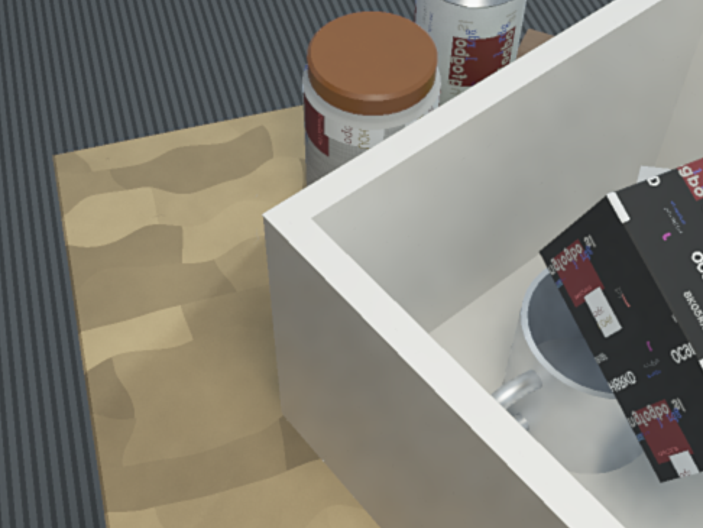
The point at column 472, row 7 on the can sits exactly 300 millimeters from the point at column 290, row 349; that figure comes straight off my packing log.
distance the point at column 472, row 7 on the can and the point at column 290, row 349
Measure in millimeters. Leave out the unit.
300
